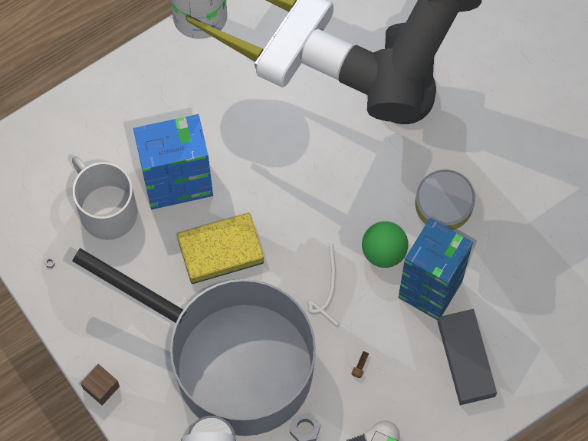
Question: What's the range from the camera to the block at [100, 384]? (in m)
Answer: 2.9

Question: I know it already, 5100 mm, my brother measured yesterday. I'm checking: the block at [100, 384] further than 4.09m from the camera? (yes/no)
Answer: Yes.

